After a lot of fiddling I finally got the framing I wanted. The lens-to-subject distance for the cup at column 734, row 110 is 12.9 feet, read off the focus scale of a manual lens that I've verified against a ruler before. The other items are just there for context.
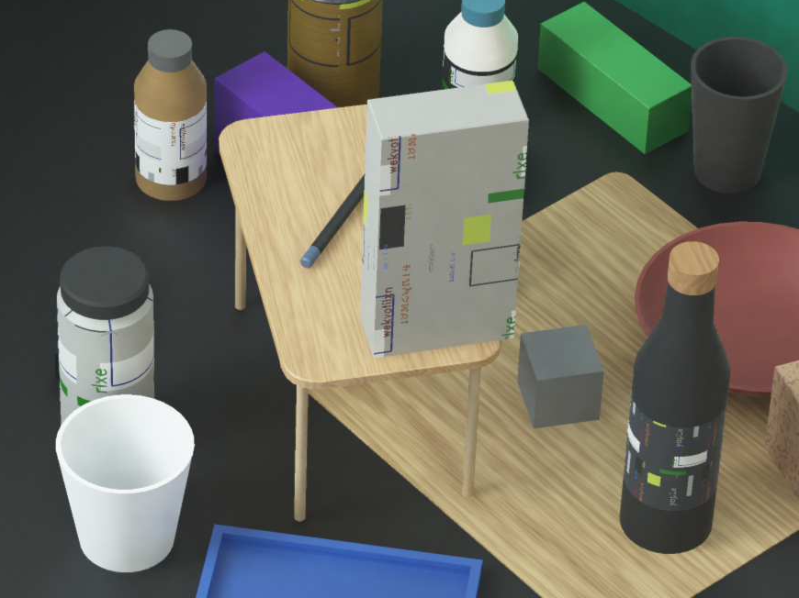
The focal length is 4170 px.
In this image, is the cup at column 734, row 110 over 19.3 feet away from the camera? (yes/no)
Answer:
no
